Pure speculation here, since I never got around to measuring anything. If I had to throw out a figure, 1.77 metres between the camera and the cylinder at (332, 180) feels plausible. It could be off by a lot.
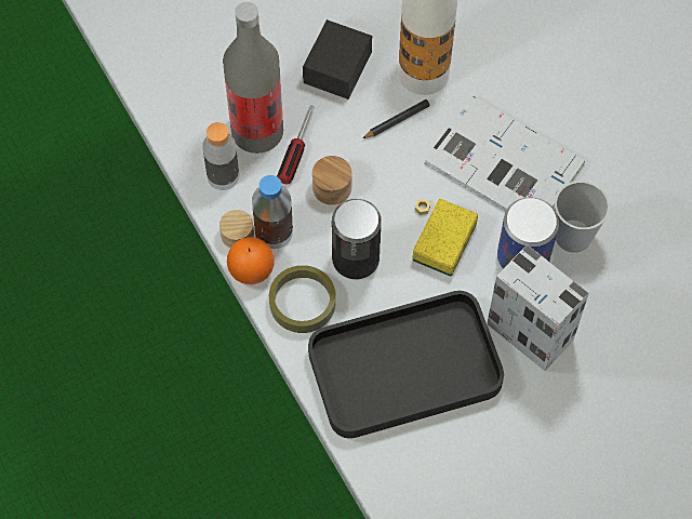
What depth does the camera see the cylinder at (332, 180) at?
Measured from the camera, the cylinder at (332, 180) is 2.29 metres away.
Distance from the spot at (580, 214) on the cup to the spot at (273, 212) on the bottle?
Going straight from the spot at (273, 212) on the bottle to the spot at (580, 214) on the cup covers 0.44 metres.
